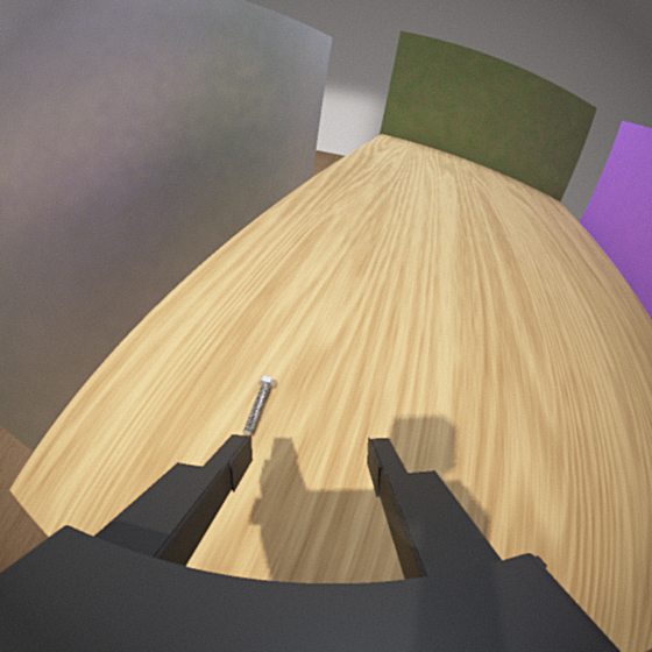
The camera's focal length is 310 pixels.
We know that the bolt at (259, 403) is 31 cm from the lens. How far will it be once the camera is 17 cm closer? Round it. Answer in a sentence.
That would be 14 cm.
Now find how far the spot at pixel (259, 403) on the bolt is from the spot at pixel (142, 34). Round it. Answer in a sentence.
It comes to 93 cm.
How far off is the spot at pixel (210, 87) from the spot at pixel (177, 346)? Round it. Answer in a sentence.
It comes to 97 cm.
